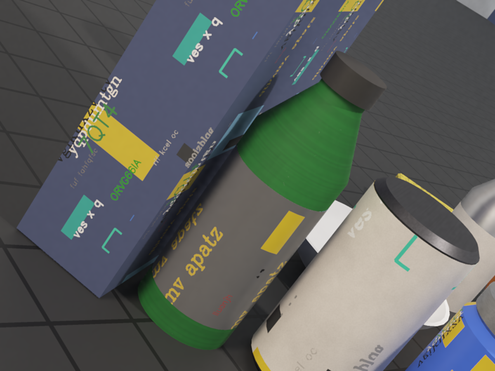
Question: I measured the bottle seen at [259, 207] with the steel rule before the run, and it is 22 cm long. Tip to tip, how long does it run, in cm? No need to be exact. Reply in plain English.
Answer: The overall length of the bottle seen at [259, 207] works out to 22 cm.

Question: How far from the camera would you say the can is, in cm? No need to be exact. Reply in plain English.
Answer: Along the camera's viewing axis, the can is 55 cm out.

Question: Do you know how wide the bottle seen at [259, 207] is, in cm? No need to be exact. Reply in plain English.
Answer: The width across the bottle seen at [259, 207] works out to 7 cm.

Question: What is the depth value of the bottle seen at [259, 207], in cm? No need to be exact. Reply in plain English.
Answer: The bottle seen at [259, 207] has a depth from the camera of 54 cm.

